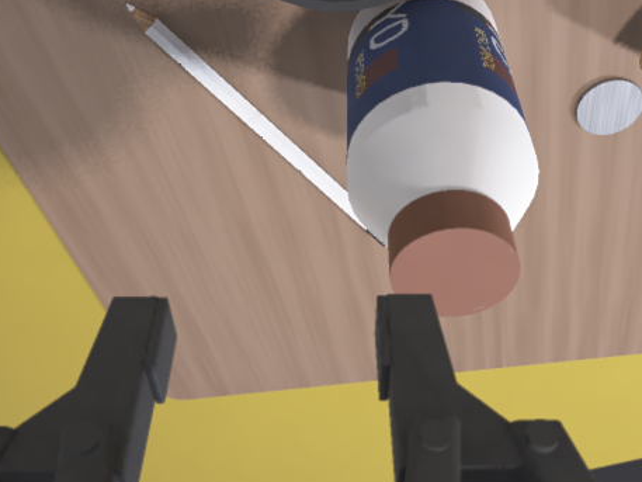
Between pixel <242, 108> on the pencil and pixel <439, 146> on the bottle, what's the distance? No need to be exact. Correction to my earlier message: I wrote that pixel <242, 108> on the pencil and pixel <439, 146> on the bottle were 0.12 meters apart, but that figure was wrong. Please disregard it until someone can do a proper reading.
around 0.1 meters
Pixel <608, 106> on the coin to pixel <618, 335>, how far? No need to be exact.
around 0.14 meters
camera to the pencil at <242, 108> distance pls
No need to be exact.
around 0.25 meters
